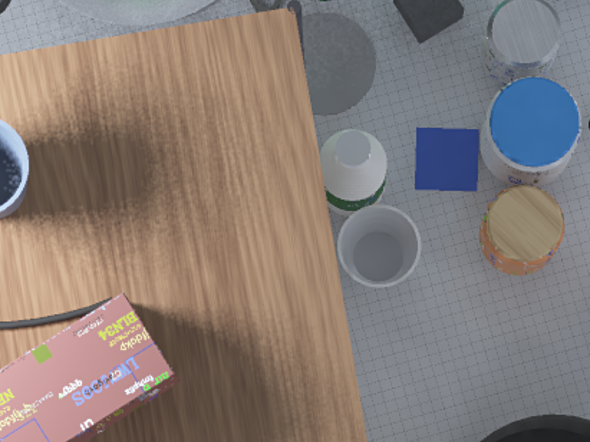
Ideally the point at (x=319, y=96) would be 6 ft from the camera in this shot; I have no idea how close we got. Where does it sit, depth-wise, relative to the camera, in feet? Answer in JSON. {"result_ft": 9.7}
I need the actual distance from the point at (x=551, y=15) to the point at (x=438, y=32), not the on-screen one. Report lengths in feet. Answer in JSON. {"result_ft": 0.5}
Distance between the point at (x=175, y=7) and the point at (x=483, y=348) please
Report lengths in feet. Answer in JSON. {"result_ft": 1.4}
